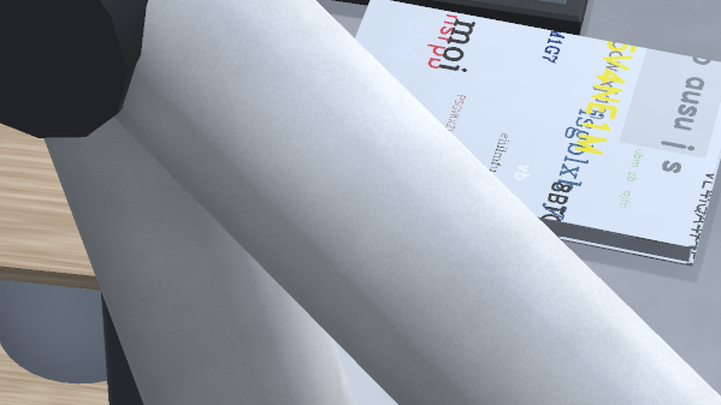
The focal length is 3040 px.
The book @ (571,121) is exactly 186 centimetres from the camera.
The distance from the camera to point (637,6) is 196 centimetres.
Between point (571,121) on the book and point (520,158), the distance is 5 centimetres.
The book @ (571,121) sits 186 centimetres from the camera.
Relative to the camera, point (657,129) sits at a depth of 186 centimetres.
